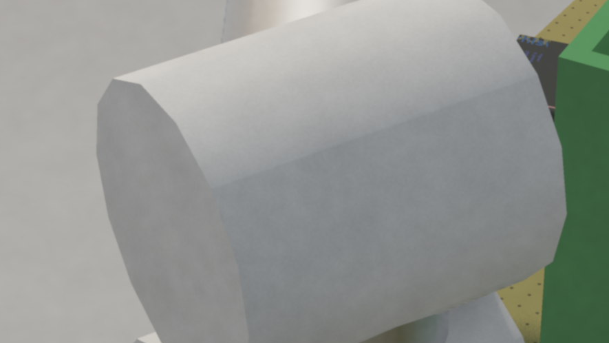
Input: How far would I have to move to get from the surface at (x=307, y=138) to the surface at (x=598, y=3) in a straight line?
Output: 64.3 cm
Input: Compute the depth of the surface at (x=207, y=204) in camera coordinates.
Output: 48.2 cm
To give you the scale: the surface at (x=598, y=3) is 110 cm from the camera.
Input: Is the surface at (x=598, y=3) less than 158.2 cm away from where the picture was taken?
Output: yes
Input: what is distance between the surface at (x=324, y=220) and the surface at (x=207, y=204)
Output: 2.9 cm
